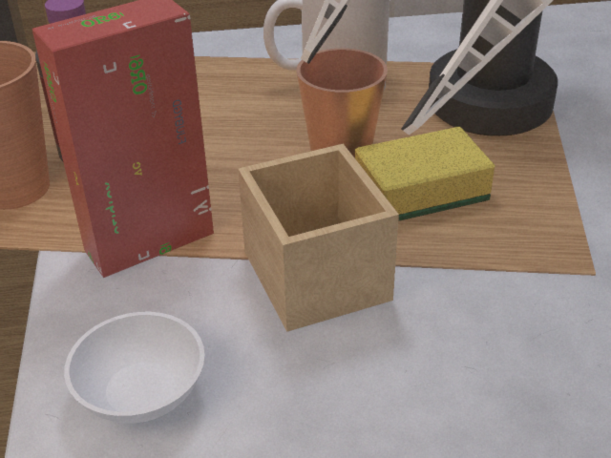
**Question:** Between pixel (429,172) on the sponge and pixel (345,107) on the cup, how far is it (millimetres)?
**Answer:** about 85 mm

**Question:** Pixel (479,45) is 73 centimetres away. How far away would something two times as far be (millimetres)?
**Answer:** 1460 mm

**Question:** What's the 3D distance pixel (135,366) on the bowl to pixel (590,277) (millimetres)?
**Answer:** about 324 mm

